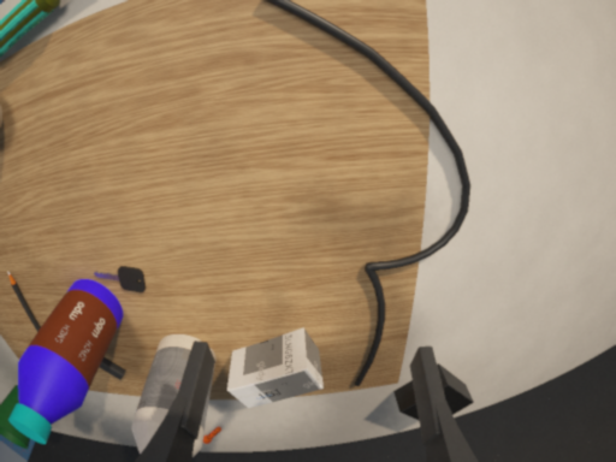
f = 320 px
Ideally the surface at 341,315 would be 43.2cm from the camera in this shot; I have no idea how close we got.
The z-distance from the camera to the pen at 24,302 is 23.1cm.
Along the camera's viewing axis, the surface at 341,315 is 25.7cm out.
